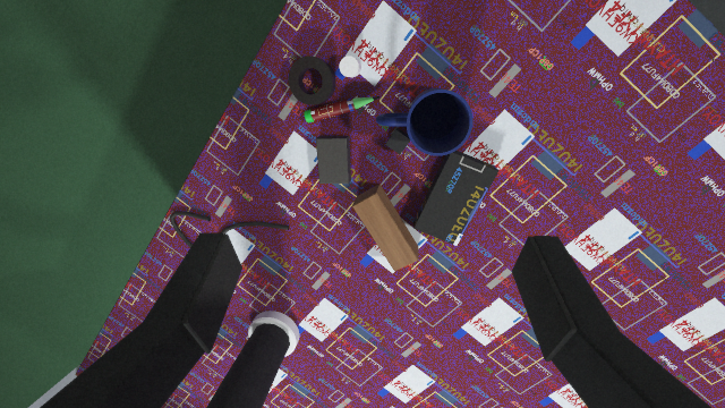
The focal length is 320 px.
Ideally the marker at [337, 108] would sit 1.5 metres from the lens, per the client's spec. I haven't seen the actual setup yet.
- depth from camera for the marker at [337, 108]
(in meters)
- Approx. 0.419 metres.
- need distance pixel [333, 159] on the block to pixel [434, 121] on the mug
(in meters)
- Approx. 0.141 metres.
